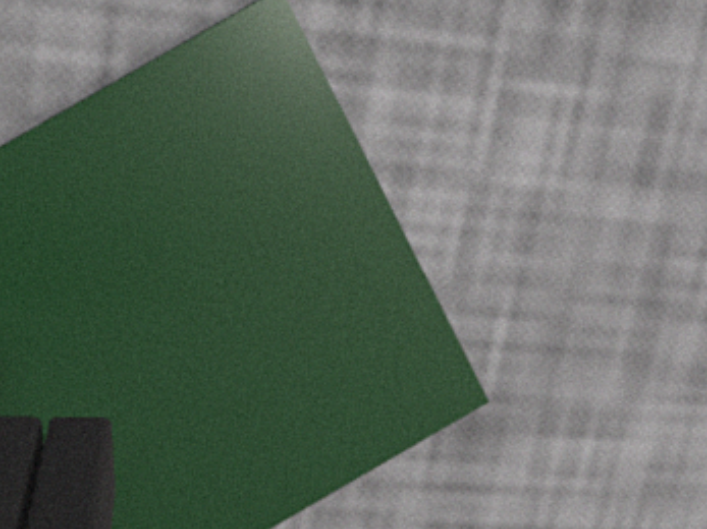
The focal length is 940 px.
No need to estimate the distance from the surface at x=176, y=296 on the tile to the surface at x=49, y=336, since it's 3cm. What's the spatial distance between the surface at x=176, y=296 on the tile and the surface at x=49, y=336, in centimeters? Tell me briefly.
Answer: 3 cm, going by the figure you gave.
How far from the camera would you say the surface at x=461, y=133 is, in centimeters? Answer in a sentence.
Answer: The camera is 22.4 cm from the surface at x=461, y=133.
